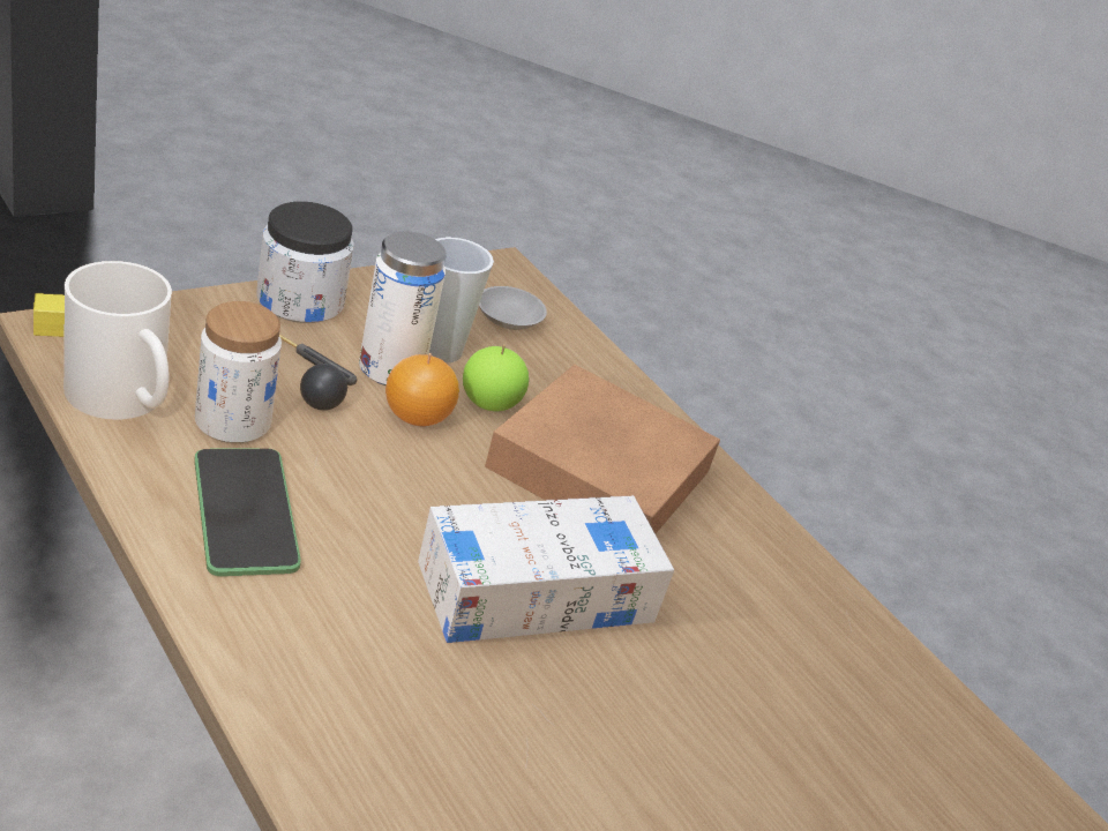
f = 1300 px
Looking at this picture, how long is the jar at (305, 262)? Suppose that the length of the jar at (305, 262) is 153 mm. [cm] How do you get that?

Real size = 15.3 cm (given)
Answer: 15.3 cm
